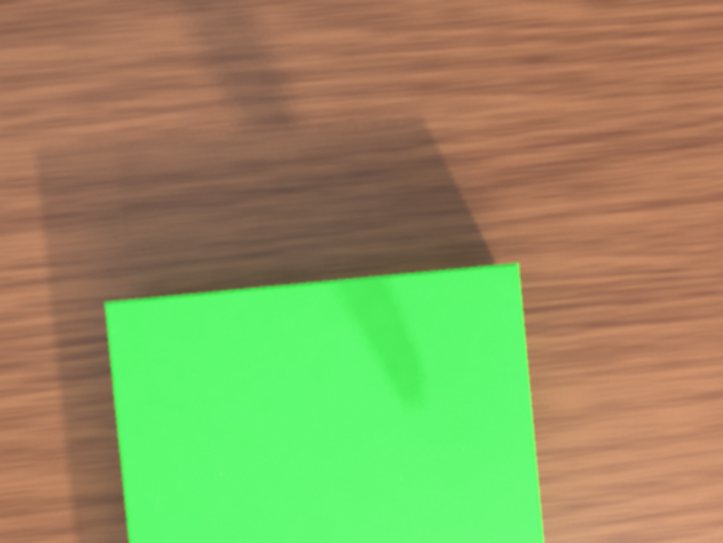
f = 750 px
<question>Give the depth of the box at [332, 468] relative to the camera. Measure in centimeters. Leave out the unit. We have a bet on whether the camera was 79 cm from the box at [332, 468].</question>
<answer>16.9</answer>
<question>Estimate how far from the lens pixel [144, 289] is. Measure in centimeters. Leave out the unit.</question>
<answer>19.2</answer>
